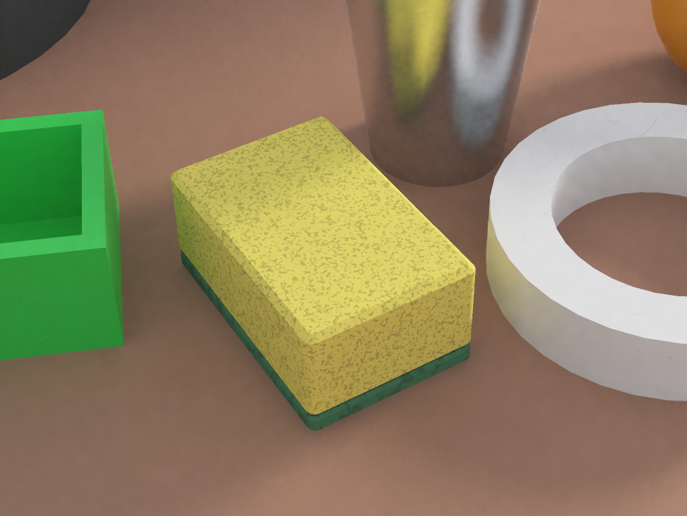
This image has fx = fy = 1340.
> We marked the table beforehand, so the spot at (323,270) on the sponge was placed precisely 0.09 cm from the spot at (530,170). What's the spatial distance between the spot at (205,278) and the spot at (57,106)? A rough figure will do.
0.12 m.
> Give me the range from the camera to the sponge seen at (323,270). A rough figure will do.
0.38 m.
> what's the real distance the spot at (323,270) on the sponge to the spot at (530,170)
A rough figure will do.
Roughly 0.09 m. The 0.09 cm figure must have the wrong number or unit.
